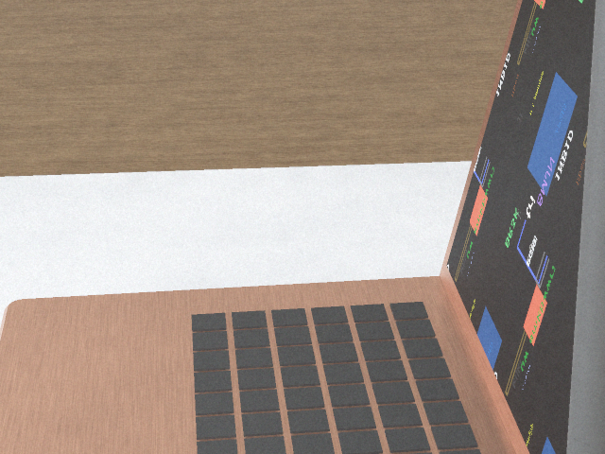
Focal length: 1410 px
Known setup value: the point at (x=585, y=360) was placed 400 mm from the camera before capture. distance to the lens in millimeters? 400 mm
